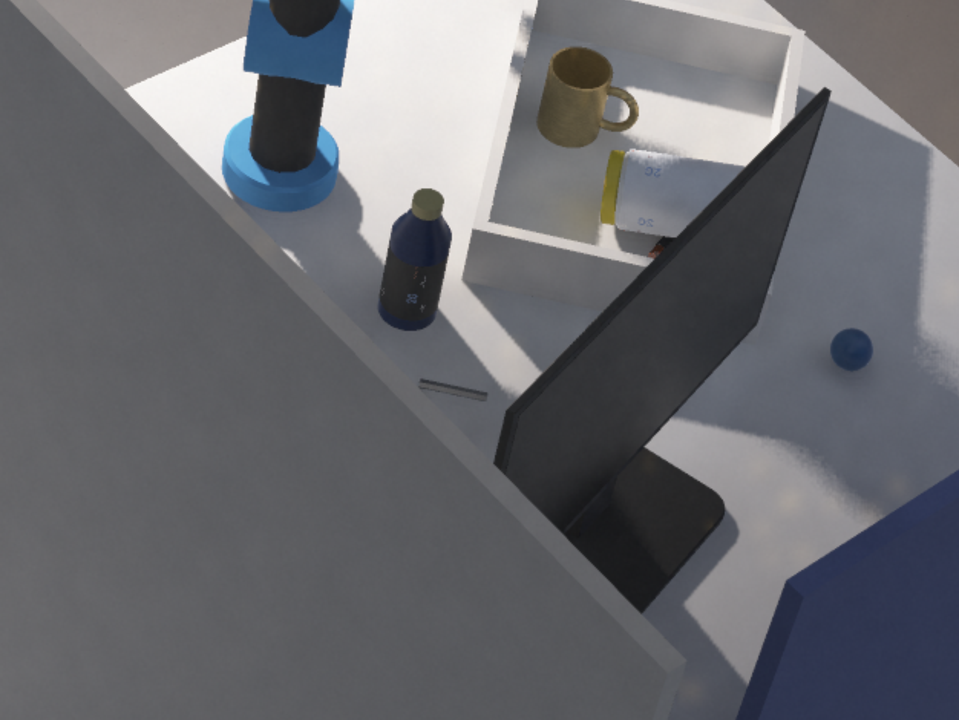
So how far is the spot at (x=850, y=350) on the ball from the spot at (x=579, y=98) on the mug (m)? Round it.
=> About 0.4 metres
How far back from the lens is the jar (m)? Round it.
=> About 3 metres
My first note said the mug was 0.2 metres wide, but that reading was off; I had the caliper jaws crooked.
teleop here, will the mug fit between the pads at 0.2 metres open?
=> Yes
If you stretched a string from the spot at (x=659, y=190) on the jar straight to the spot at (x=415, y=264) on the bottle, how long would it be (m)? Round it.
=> About 0.3 metres
